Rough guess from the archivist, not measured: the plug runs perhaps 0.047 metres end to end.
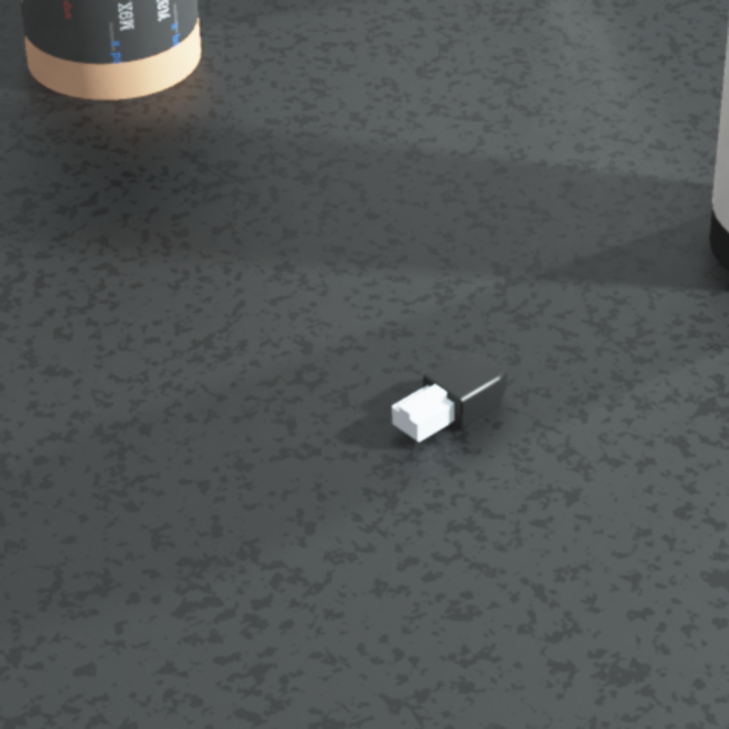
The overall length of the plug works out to 0.038 metres.
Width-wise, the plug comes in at 0.02 metres.
